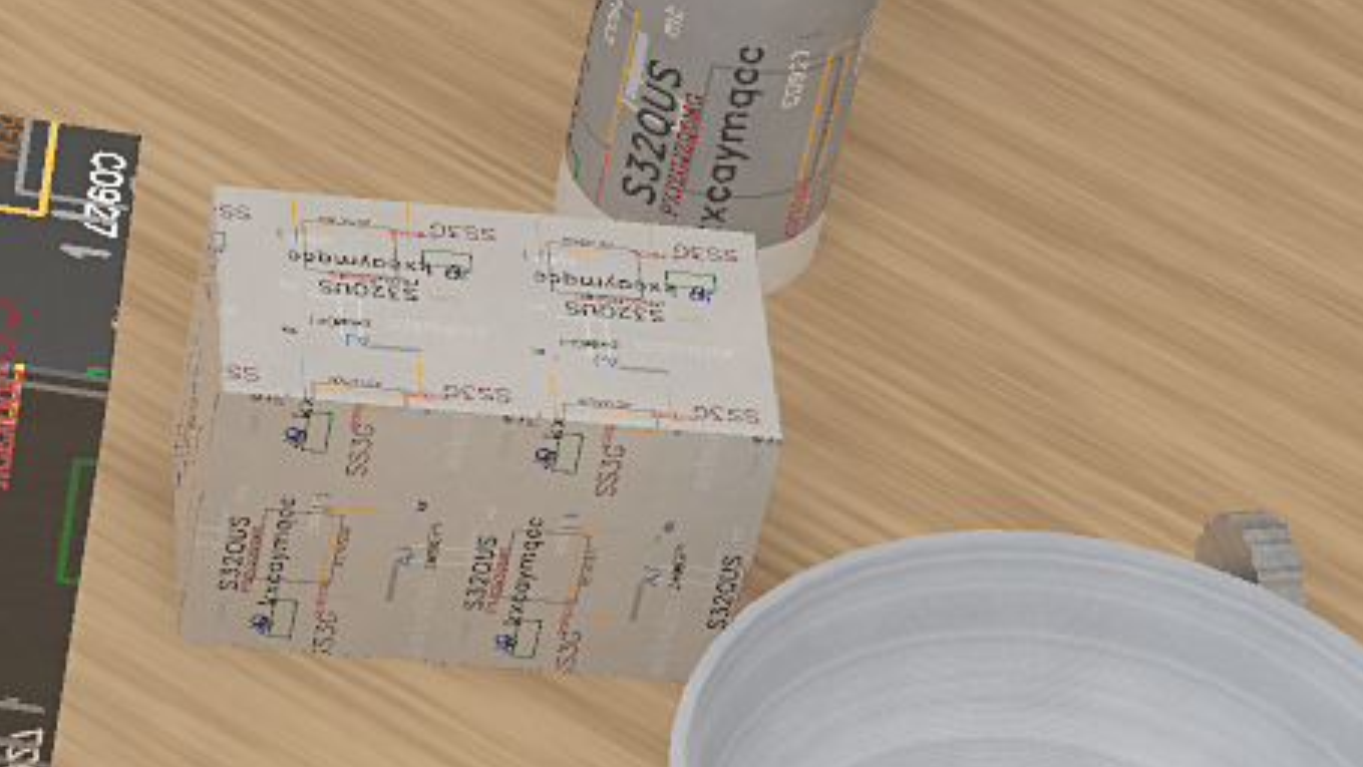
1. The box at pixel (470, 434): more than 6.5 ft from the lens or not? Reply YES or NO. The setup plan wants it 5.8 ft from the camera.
NO
